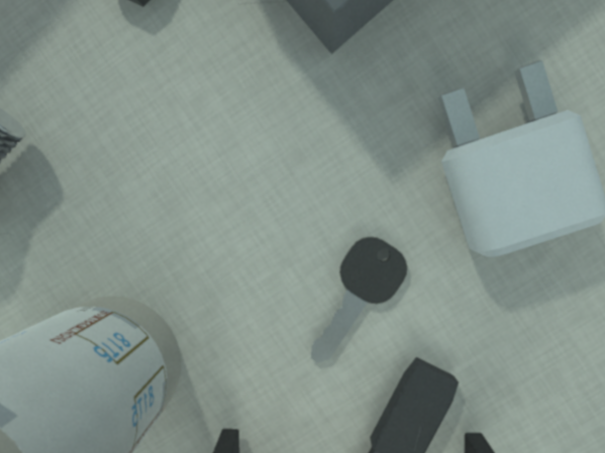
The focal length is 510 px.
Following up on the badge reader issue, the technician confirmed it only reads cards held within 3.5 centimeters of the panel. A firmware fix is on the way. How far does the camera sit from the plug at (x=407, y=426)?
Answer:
About 15 centimeters
